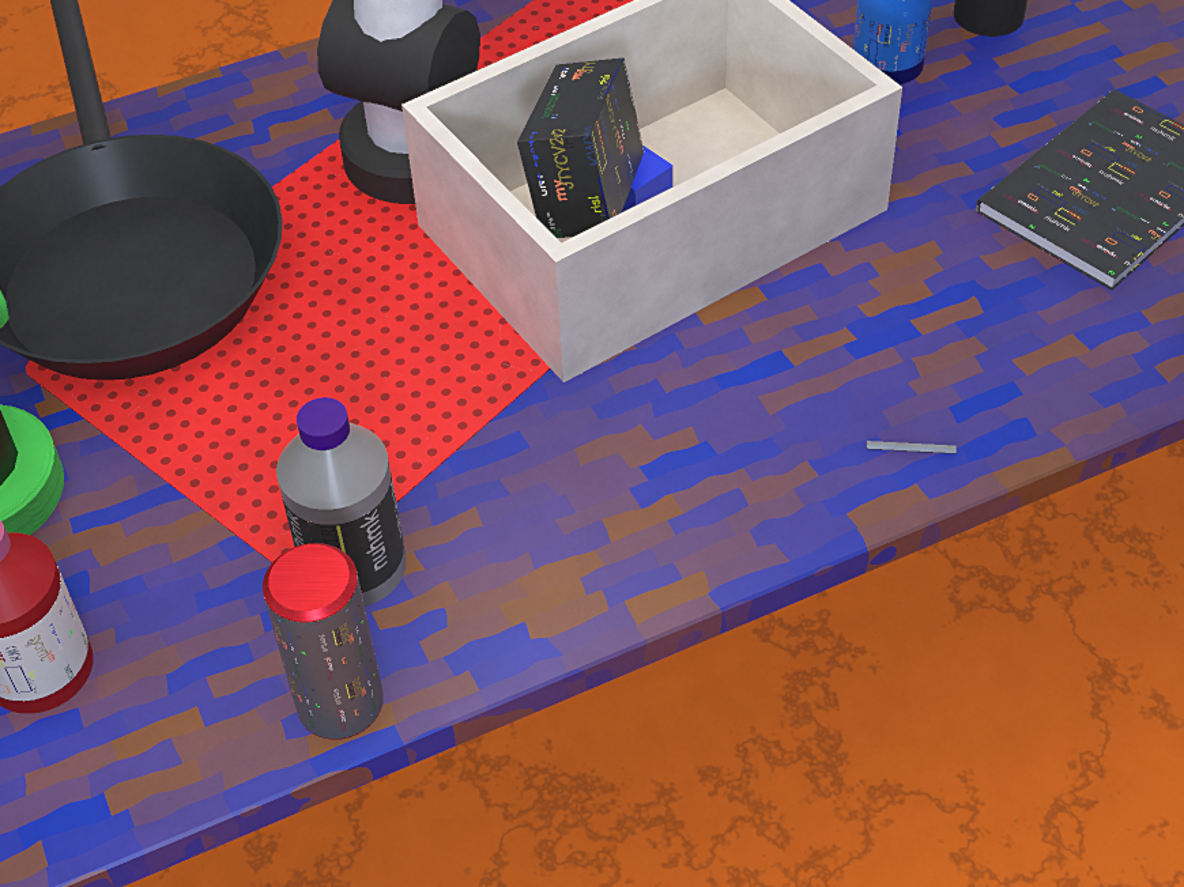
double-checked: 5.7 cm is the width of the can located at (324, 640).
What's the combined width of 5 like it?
28.5 cm.
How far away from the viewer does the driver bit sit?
138.4 cm.
